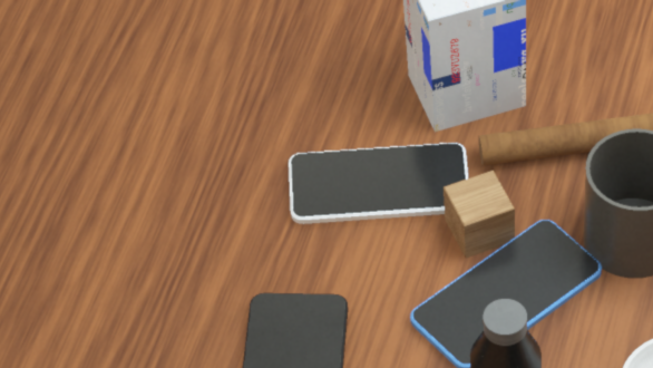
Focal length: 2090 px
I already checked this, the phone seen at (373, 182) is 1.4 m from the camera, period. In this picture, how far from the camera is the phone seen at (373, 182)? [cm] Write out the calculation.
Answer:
Distance ≈ 140.0 cm, as given
So the depth is 140.0 cm.
